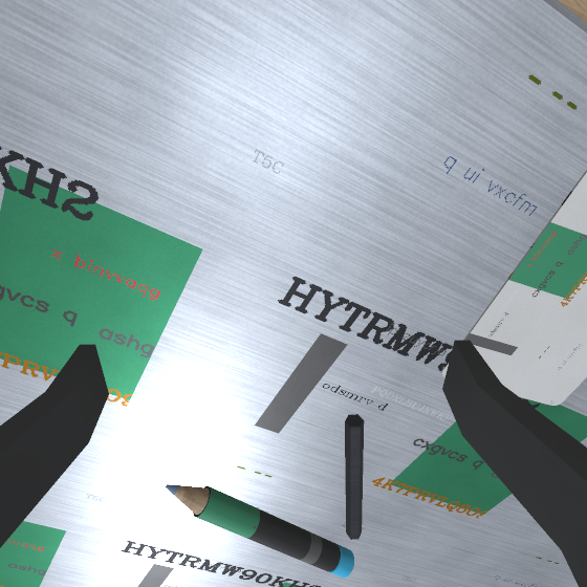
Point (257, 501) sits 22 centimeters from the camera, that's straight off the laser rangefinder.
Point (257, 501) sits 22 centimeters from the camera.
